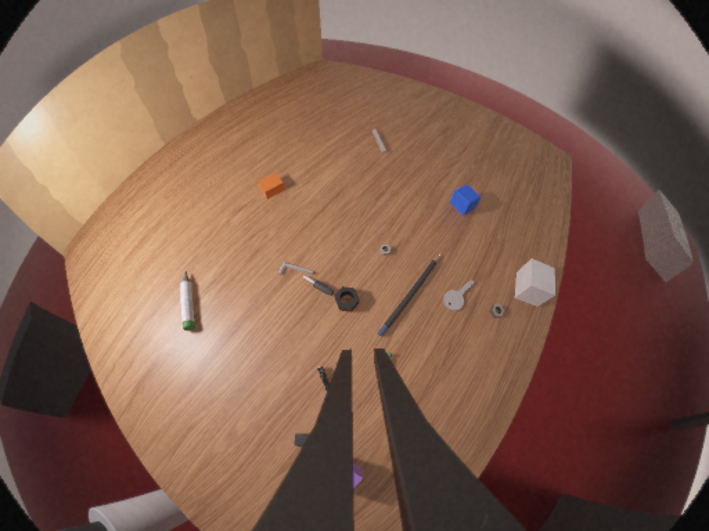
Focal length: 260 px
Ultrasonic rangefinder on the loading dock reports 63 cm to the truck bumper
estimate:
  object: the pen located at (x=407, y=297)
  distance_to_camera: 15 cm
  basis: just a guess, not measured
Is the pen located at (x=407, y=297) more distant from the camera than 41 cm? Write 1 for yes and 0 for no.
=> 0
